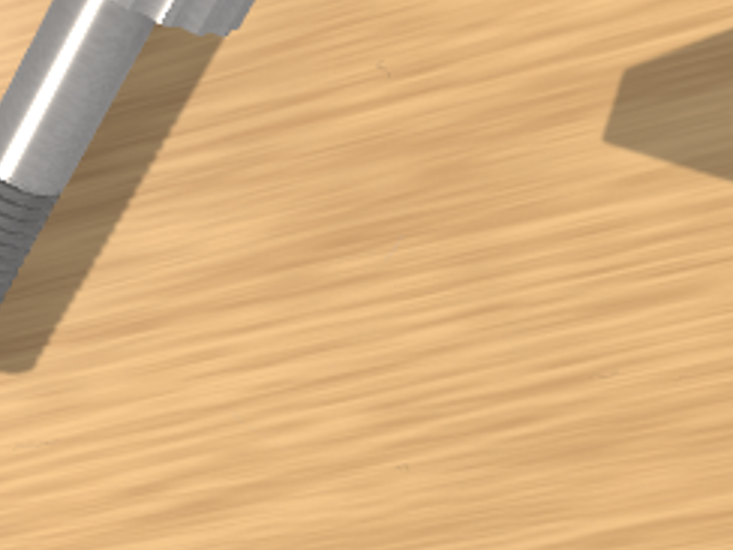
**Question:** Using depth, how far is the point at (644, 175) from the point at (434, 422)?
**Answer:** Approx. 4.2 centimeters.

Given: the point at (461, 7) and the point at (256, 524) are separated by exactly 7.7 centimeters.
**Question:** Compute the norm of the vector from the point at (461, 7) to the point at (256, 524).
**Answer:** 7.7 centimeters.

